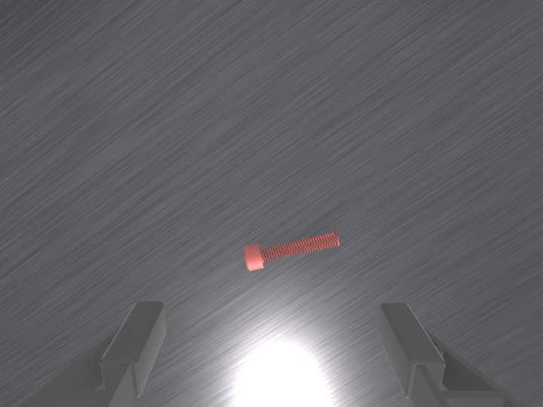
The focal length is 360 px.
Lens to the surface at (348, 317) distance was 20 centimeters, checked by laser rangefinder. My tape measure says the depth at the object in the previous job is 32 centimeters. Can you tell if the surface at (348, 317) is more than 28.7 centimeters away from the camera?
no
